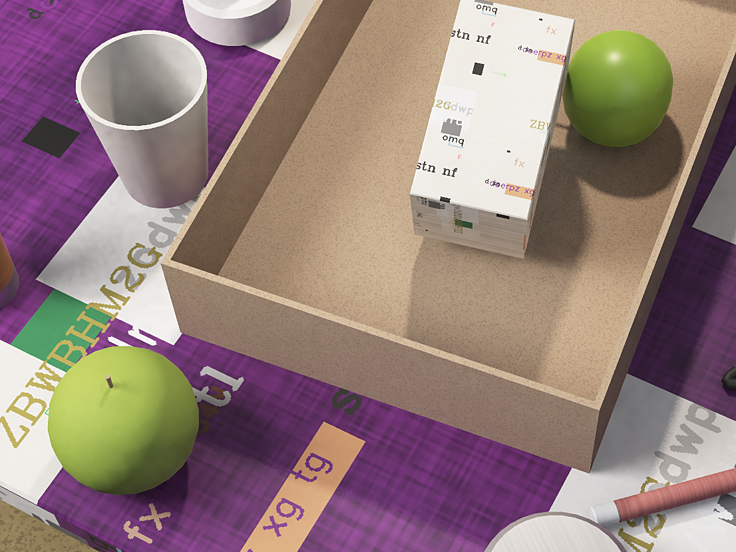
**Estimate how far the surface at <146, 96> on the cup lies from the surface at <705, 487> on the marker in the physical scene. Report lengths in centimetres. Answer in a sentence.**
The direct distance between the surface at <705, 487> on the marker and the surface at <146, 96> on the cup works out to 42.3 centimeters.

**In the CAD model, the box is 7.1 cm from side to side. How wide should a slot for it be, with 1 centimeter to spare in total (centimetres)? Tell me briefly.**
Going by the figure you gave, it's 8.1 centimeters.

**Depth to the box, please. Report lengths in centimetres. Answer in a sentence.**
The z-distance from the camera to the box is 88.6 centimeters.

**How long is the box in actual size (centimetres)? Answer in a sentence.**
The true length of the box, not its pixel size, is 14.4 centimeters.

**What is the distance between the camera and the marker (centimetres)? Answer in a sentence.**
The marker has a depth from the camera of 85.9 centimeters.

